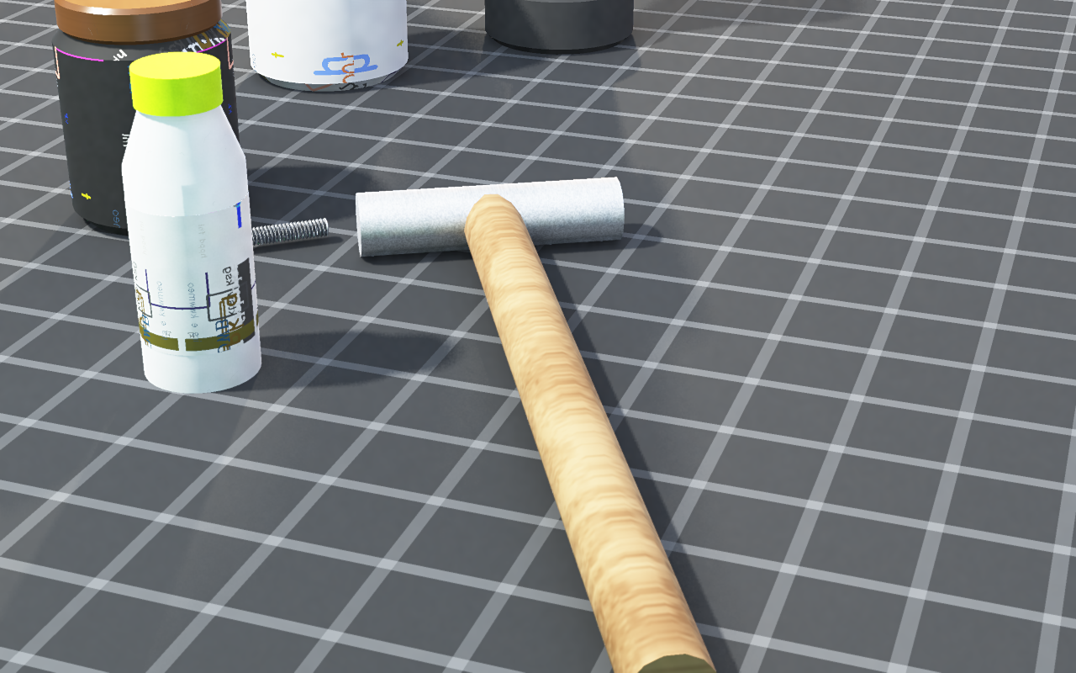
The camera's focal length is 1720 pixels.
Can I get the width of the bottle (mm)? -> 42
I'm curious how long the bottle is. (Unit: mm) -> 119
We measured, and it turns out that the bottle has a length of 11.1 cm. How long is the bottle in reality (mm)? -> 111
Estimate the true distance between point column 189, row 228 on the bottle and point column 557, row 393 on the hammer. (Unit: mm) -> 129
